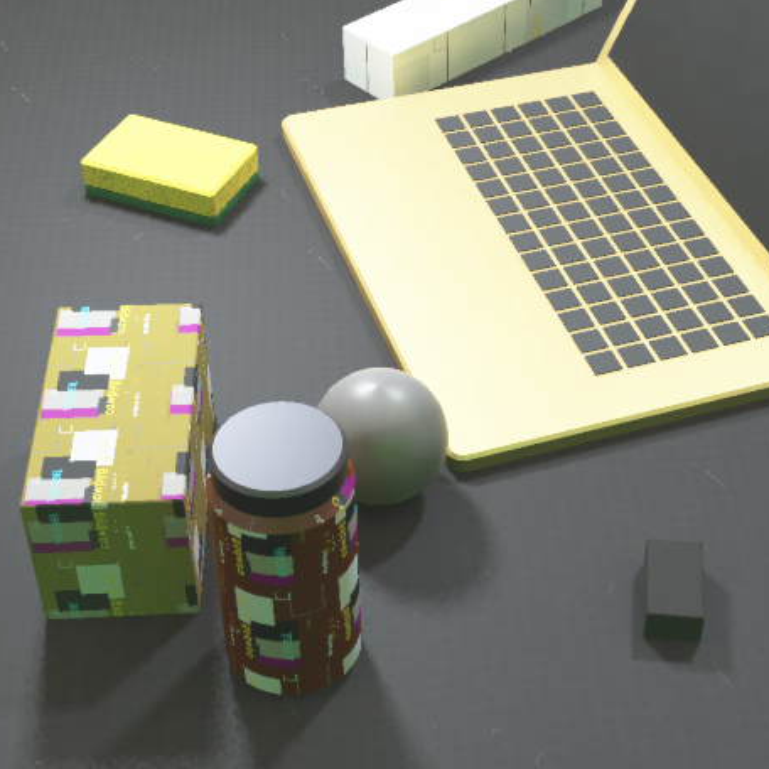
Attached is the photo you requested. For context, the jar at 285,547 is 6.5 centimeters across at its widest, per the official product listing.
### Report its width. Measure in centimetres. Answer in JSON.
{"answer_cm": 6.5}

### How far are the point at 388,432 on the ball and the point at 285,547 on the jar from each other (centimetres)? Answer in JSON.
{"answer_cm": 13.9}

